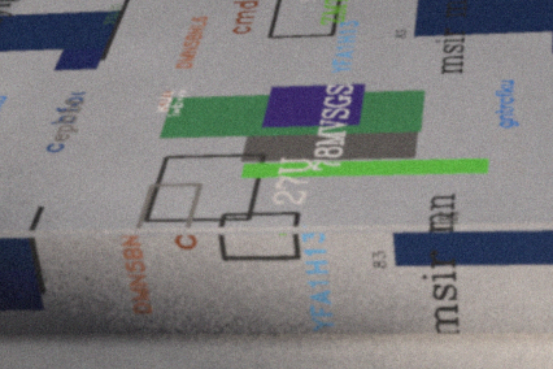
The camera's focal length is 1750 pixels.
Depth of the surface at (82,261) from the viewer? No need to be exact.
Approx. 14 in.

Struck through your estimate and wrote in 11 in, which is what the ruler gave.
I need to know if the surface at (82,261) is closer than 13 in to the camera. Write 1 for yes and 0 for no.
1

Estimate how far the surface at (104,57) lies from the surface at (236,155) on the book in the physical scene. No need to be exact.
Approx. 2 in.

